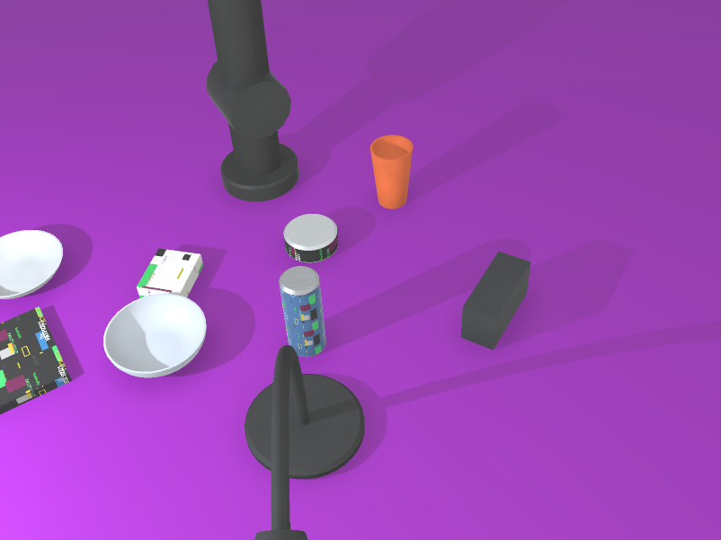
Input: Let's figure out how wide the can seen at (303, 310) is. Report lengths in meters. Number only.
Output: 0.05
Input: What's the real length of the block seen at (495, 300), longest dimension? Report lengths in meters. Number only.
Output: 0.135
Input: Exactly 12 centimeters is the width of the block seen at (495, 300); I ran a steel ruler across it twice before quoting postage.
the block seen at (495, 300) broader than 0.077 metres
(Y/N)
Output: Y
